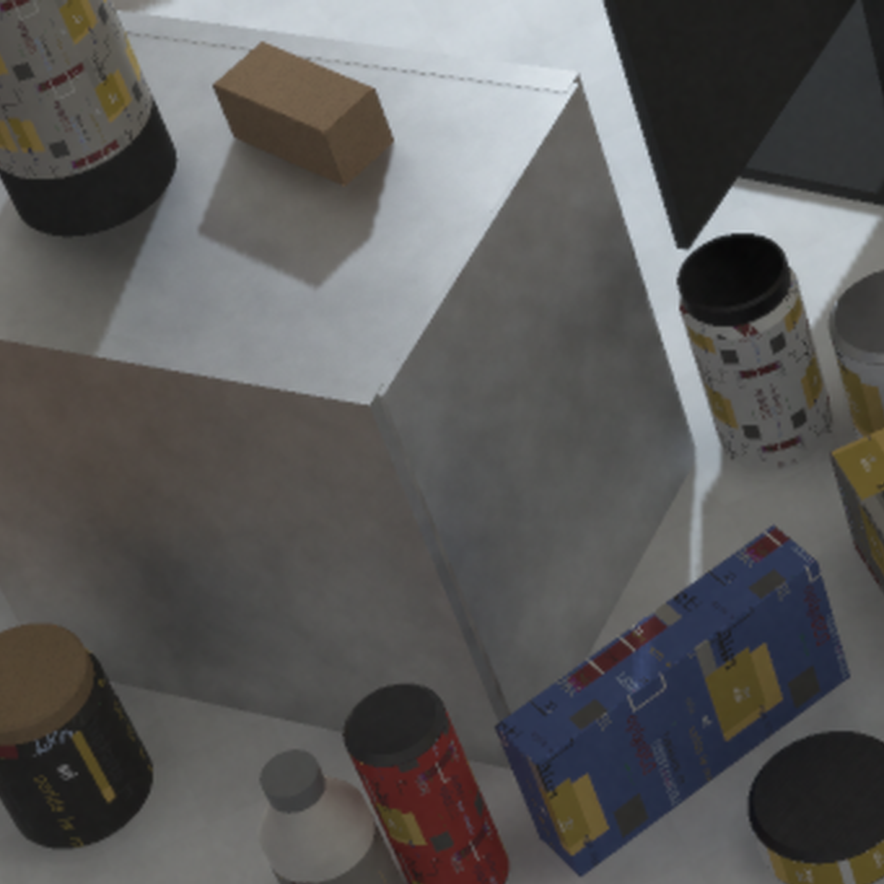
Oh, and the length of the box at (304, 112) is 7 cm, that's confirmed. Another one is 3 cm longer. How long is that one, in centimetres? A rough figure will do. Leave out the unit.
10
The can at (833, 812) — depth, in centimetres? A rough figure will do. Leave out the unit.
137
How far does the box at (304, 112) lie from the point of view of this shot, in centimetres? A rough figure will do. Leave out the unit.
136
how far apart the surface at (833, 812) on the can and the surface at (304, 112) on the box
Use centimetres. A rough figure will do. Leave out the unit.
34
